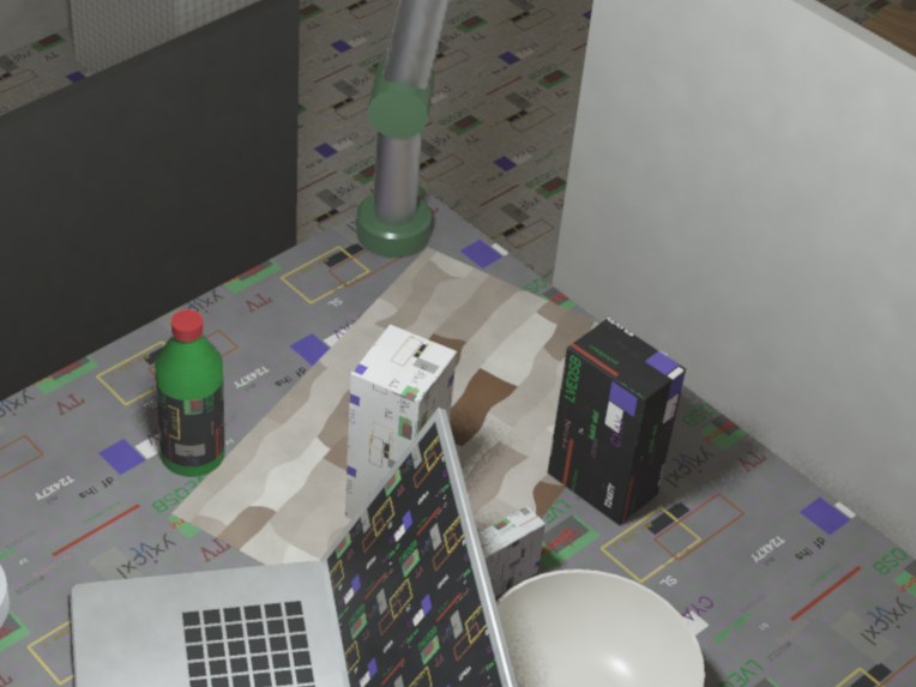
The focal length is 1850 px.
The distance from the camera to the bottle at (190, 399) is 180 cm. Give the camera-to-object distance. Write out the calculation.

Distance = 180.0 cm, as given
No estimate is needed, so the answer is 180.0 cm.
